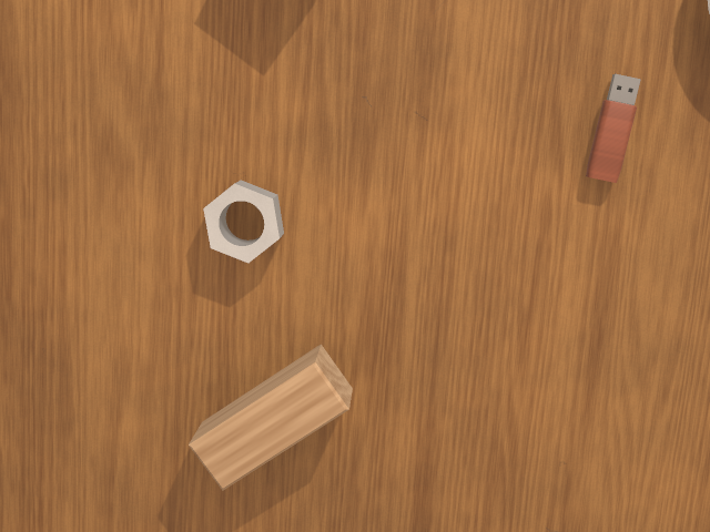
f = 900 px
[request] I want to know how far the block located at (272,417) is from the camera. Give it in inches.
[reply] About 16.2 in
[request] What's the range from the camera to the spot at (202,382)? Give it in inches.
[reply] About 17.5 in
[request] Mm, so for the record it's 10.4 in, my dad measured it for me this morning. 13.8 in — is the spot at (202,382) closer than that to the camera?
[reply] Yes
